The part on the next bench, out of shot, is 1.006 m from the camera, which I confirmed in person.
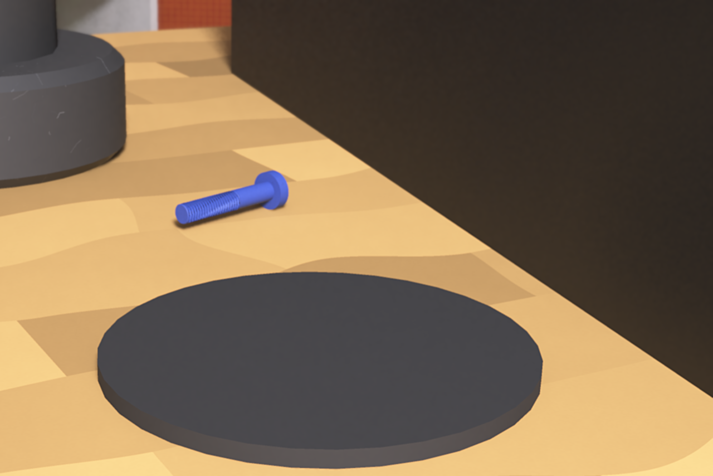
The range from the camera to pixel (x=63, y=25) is 1.763 m.
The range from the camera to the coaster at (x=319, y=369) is 0.28 m.
